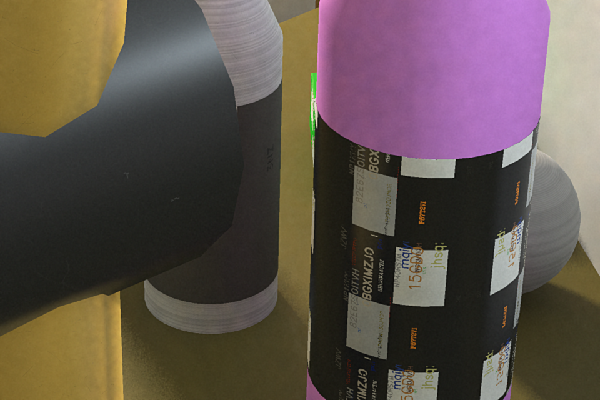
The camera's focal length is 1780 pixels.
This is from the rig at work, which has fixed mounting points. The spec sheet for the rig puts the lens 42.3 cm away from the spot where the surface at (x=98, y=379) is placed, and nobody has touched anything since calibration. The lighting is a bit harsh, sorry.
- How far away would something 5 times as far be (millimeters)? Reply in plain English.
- Going by the figure you gave, it's 2115 millimetres.
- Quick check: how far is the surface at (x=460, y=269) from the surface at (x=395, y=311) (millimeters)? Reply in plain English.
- It comes to 22 millimetres.
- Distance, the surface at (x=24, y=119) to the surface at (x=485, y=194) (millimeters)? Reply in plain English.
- It comes to 153 millimetres.
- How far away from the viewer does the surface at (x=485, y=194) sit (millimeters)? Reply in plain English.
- 476 millimetres from the camera.
